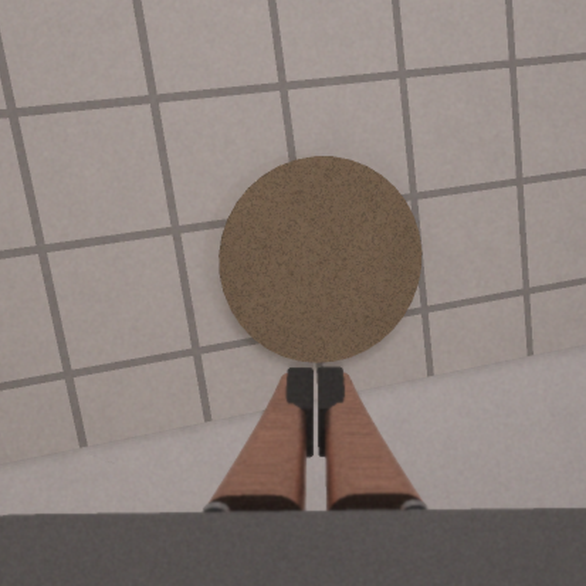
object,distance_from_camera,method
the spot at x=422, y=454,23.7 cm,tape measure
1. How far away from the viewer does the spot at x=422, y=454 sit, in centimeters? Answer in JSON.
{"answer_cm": 23.7}
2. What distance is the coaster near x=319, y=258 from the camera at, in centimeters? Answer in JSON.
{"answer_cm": 21.1}
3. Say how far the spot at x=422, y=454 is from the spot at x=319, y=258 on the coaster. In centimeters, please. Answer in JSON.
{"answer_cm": 9.1}
